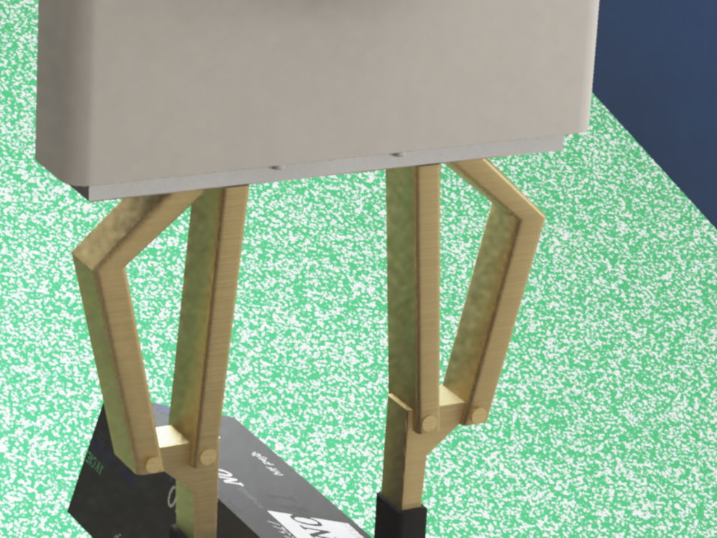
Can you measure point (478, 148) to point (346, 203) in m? 0.618 m.
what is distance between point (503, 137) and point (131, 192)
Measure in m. 0.102 m.
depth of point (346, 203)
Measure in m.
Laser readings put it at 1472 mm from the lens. 1.472 m.
